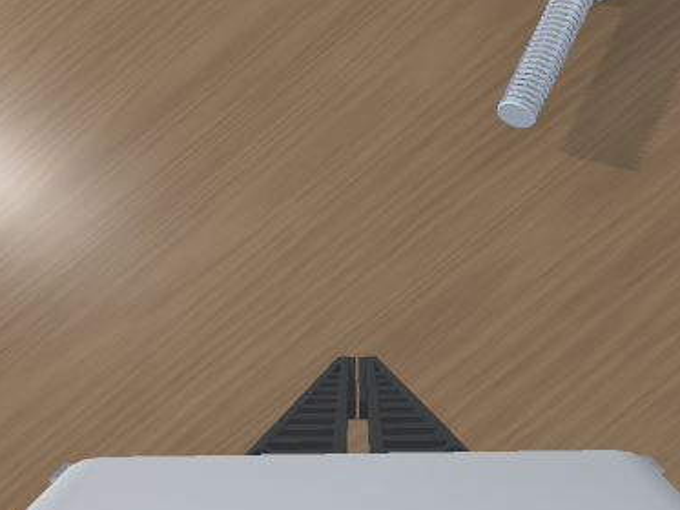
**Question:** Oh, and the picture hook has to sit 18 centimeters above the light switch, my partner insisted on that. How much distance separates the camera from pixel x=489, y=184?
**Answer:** 27.5 centimeters.

